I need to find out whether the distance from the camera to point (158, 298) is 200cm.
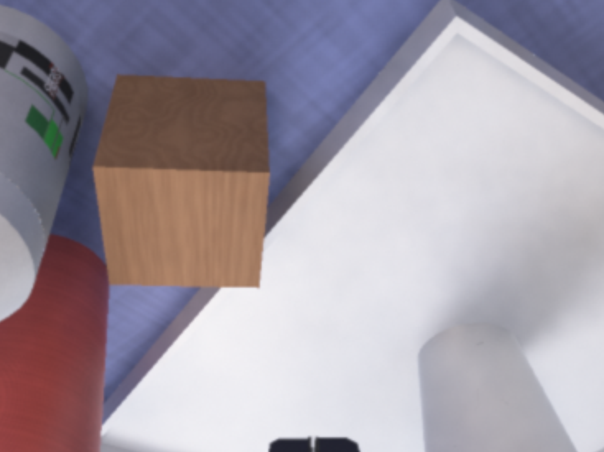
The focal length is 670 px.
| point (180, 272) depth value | 21.7cm |
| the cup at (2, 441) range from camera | 19.5cm |
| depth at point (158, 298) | 30cm |
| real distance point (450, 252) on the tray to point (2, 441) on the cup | 18.4cm |
